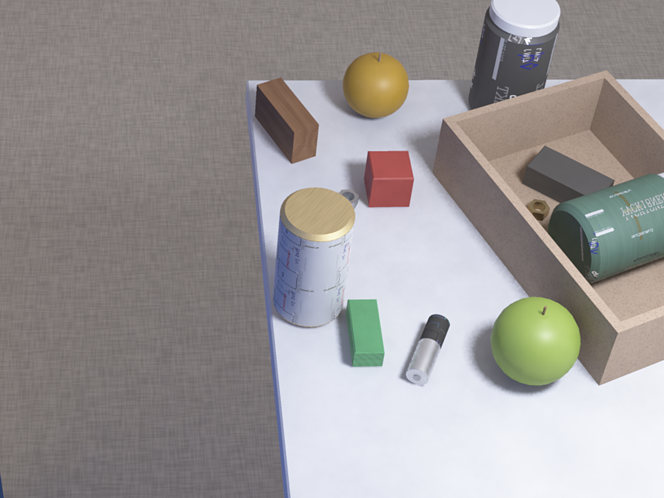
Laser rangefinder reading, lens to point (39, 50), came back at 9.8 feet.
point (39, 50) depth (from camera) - 9.8 feet
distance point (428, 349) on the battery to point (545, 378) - 0.4 feet
